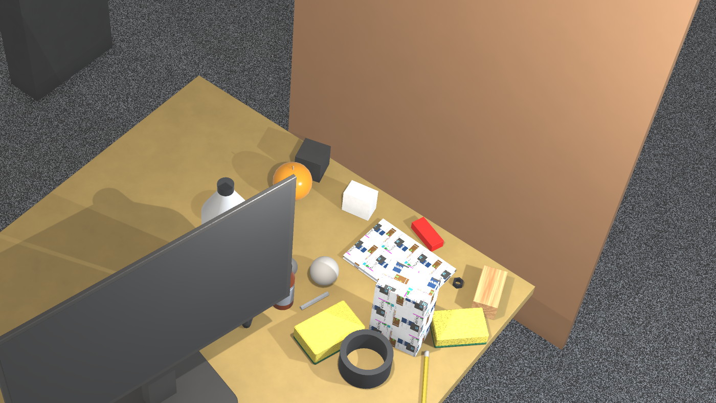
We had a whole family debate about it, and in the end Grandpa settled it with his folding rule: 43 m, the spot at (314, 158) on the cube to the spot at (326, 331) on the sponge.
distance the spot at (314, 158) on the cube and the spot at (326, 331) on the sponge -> About 0.41 m, going by the photo. Is 43 m a typo?
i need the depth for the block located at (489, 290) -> 2.32 m
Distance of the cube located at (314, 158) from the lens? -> 2.48 m
